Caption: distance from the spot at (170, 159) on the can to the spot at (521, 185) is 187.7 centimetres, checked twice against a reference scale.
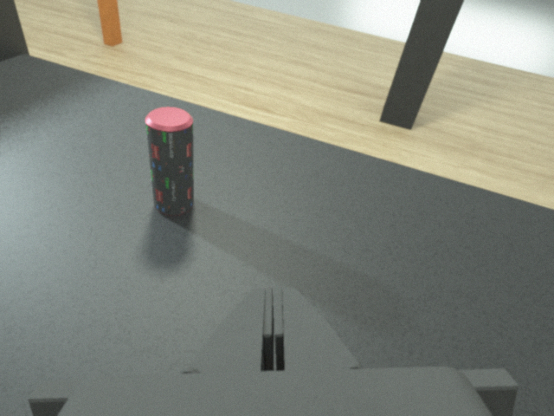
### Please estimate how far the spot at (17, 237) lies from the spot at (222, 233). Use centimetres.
I get 19.4 centimeters.

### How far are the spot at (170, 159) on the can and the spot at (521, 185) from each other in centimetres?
187.7 centimeters, going by the figure you gave.

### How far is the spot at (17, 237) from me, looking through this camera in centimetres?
35.9 centimeters from the camera.

